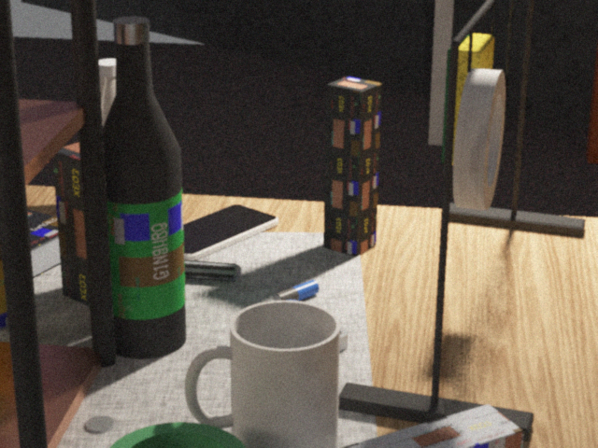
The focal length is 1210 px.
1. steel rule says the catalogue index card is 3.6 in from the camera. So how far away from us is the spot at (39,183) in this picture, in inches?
152.5 in
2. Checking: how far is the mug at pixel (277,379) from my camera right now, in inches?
35.4 in
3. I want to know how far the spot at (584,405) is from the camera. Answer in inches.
40.4 in
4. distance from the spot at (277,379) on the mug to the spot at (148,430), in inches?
4 in
